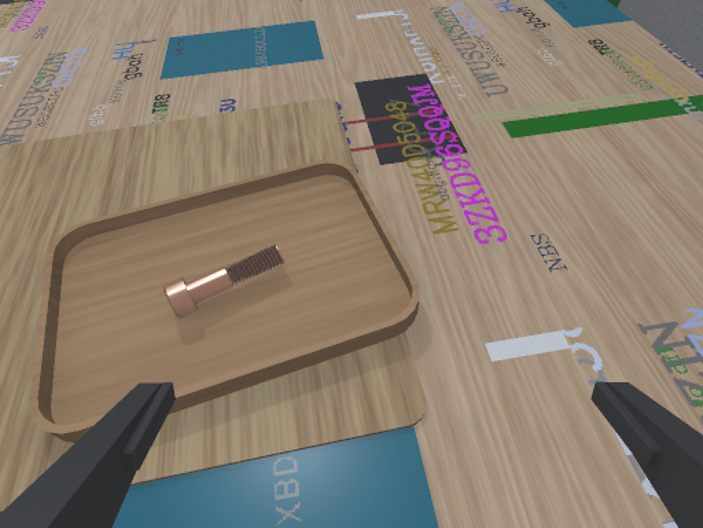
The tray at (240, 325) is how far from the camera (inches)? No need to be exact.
9 inches
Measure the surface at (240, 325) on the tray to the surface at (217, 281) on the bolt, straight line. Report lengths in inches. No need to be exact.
1 inch
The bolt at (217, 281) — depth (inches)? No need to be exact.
9 inches
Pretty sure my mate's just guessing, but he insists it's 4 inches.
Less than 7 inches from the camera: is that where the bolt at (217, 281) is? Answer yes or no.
no
